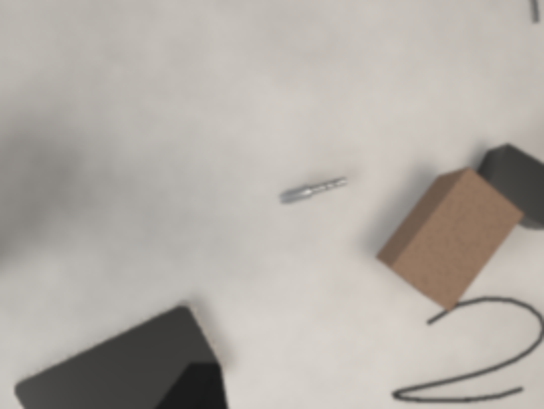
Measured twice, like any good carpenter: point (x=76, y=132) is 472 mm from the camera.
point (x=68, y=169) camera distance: 472 mm
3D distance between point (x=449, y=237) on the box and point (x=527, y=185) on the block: 92 mm
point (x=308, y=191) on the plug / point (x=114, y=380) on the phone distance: 212 mm
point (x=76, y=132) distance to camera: 472 mm
